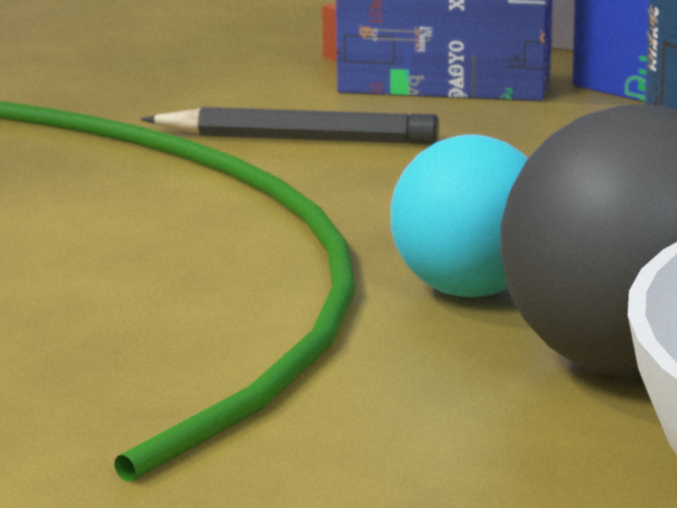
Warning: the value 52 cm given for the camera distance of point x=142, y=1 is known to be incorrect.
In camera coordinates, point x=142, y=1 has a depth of 79.3 cm.
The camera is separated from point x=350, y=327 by 46.6 cm.
